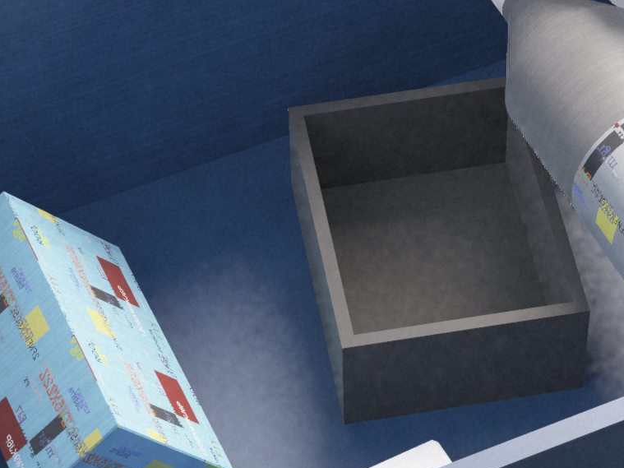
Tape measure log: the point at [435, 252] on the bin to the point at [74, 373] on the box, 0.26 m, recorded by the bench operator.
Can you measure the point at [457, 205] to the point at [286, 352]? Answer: Roughly 0.14 m.
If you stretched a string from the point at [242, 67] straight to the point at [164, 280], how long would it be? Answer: Roughly 0.12 m.
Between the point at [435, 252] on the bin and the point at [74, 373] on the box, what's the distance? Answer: 0.26 m.
